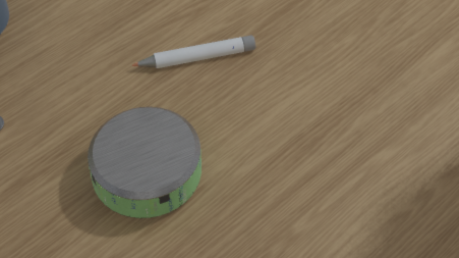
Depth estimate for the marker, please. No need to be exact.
The marker sits 80cm from the camera.
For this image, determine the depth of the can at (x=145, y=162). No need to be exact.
Along the camera's viewing axis, the can at (x=145, y=162) is 70cm out.
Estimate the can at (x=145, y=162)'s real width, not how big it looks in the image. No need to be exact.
For the can at (x=145, y=162), the width is 8cm.
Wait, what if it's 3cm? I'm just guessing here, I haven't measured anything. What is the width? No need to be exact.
For the can at (x=145, y=162), the width is 8cm.
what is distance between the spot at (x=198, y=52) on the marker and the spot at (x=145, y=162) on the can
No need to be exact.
A straight line from the spot at (x=198, y=52) on the marker to the spot at (x=145, y=162) on the can would be 14cm long.
